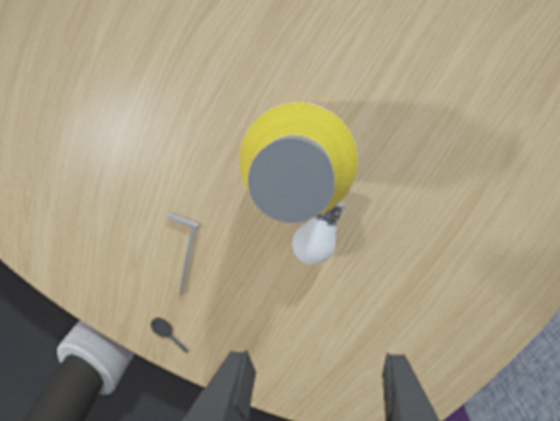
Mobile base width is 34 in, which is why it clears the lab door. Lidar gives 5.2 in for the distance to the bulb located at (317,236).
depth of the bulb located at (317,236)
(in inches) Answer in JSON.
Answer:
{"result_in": 5.2}
